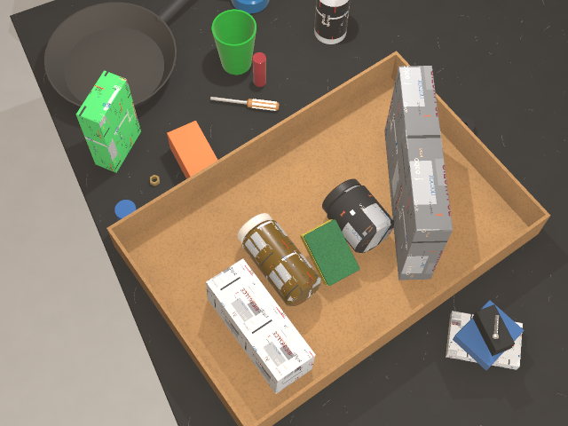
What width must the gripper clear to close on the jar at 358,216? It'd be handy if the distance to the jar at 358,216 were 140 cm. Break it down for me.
Depth ~ 141.7 cm
Endpoints: (341, 229), (376, 200)
Span in pixels = sqrt((376 - 341)**2 + (229 - 200)**2) = 45 px
Focal length ~ 870 px
True span = depth * span in pixels / focal length = 141.7 * 45 / 870 = 7.3 cm
